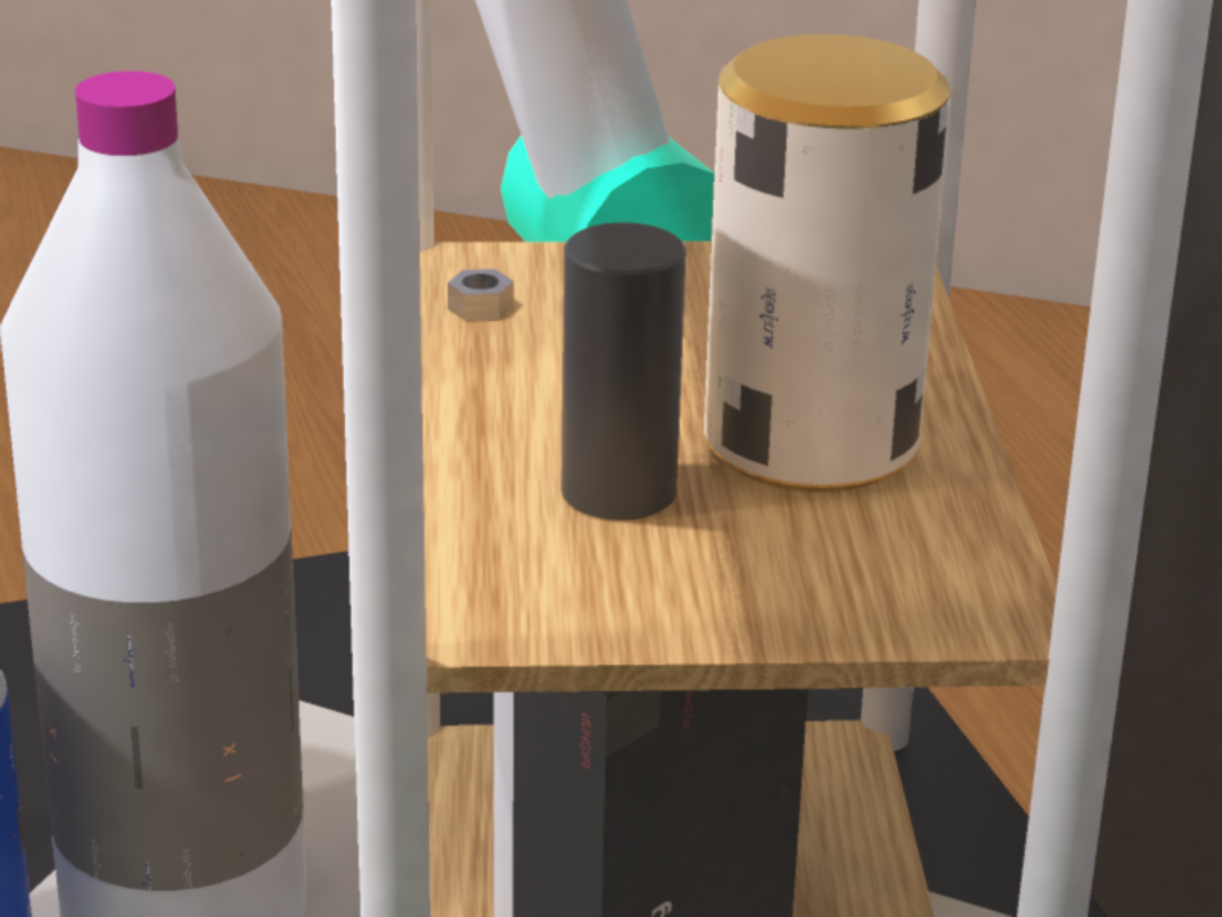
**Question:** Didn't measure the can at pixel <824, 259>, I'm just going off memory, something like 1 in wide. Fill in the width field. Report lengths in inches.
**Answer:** 2.5 in

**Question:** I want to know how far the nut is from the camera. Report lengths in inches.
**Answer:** 34.4 in

